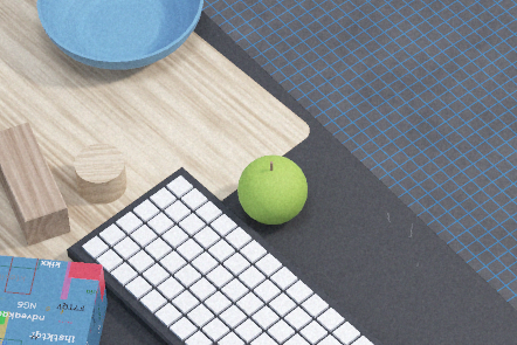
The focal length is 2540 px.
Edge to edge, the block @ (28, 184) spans 0.04 m.
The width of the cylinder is 0.04 m.
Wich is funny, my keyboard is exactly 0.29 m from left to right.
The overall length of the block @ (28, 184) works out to 0.11 m.
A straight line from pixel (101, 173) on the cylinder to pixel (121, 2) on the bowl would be 0.22 m long.
